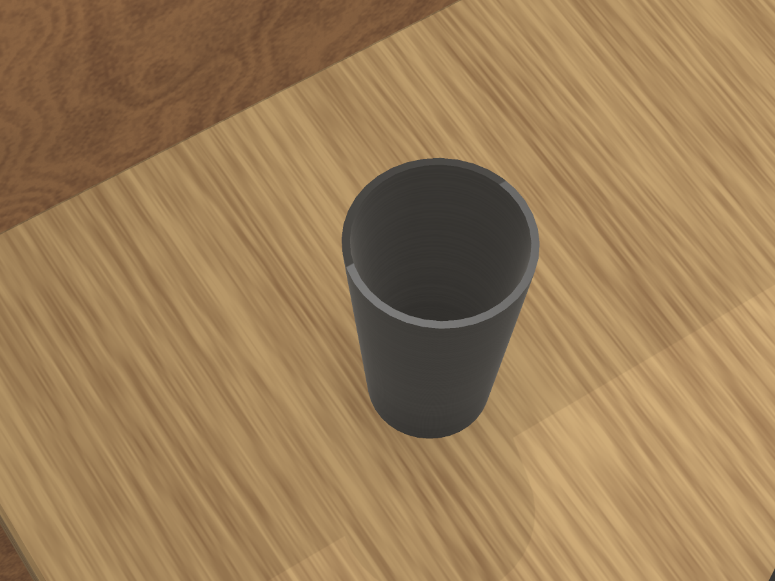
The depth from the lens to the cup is 0.81 m.
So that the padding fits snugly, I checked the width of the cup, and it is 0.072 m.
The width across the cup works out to 0.072 m.
